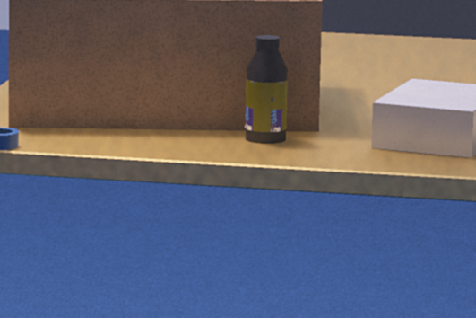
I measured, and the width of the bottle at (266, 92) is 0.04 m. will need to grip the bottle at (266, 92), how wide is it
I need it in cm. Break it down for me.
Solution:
True span: about 4.0 cm (given)
No estimate is needed, so the answer is 4.0 cm.
